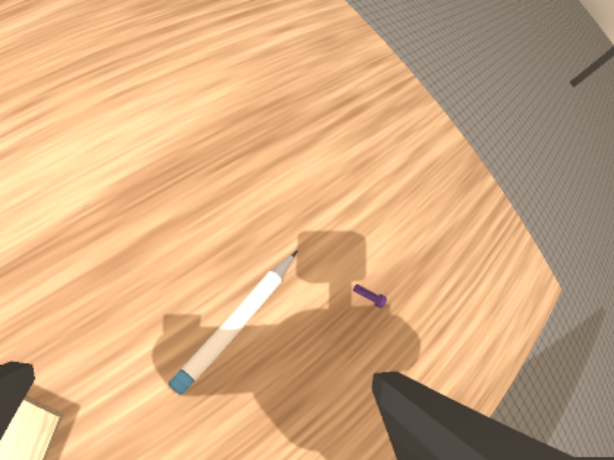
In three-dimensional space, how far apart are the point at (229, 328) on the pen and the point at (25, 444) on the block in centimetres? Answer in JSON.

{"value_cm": 13}

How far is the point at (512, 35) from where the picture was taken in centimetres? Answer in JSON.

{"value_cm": 200}

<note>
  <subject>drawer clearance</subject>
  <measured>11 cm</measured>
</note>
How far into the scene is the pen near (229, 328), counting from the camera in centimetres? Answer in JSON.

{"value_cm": 24}

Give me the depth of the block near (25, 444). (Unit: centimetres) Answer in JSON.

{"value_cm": 17}

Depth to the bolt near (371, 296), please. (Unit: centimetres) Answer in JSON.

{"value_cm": 30}

